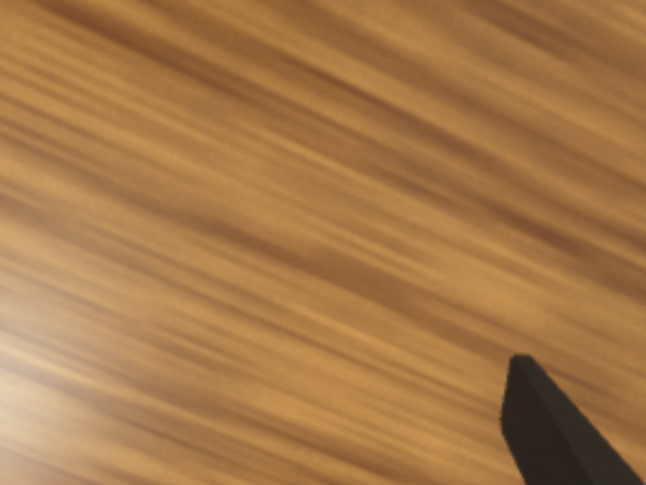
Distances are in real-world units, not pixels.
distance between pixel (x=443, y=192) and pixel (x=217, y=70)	5.8 cm
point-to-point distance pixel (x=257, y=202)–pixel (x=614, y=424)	10.9 cm
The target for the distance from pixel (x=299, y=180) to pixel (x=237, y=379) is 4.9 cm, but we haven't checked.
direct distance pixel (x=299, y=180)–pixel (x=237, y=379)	5.4 cm
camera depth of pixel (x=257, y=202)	23.2 cm
